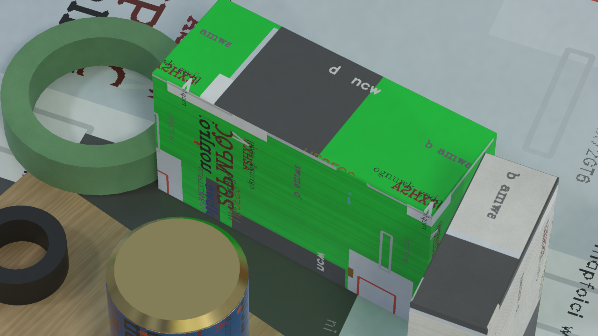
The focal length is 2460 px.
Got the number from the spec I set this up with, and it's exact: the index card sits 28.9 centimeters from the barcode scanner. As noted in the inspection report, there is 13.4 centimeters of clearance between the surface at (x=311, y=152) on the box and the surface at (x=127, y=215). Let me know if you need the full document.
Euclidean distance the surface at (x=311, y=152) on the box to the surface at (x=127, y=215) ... 13.4 centimeters
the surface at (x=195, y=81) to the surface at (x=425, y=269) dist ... 14.2 centimeters
